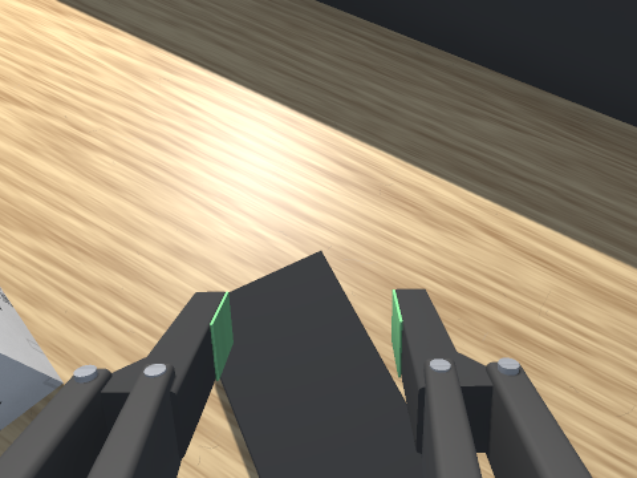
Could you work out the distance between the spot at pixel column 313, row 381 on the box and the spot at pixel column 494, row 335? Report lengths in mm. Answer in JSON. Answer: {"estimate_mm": 109}
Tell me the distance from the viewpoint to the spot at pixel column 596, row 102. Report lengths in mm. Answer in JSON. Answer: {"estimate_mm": 344}
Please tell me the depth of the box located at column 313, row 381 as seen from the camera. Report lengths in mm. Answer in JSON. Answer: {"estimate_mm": 232}
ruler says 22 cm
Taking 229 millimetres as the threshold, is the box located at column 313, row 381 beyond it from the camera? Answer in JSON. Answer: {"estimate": false}
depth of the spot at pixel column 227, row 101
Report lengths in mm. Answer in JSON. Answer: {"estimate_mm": 349}
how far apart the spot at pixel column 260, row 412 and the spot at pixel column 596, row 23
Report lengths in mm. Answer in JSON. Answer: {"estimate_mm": 284}
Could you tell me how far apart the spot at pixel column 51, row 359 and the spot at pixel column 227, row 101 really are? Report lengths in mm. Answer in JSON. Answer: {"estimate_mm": 191}
